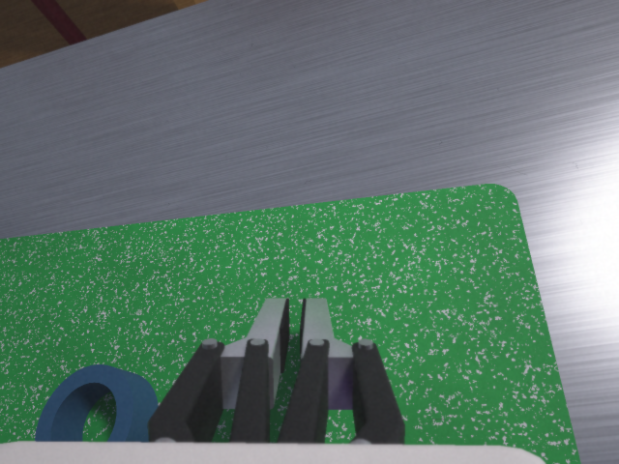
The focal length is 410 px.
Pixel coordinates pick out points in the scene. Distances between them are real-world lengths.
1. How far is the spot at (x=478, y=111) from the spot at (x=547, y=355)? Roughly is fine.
approximately 13 cm
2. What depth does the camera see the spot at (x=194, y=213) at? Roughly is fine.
approximately 25 cm
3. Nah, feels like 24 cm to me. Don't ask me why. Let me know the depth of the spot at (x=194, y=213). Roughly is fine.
approximately 25 cm
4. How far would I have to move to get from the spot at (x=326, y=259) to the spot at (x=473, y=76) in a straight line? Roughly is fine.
approximately 14 cm
